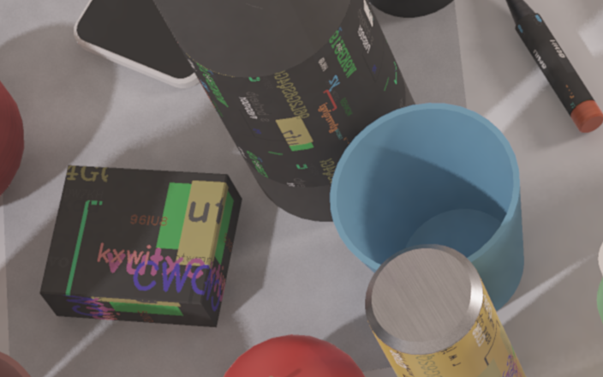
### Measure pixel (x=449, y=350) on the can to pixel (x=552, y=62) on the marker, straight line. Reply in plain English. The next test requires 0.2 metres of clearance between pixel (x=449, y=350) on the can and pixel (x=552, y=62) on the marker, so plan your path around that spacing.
Around 0.23 metres, point to point.

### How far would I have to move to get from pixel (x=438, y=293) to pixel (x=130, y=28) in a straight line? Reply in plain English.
Just about 0.32 metres.

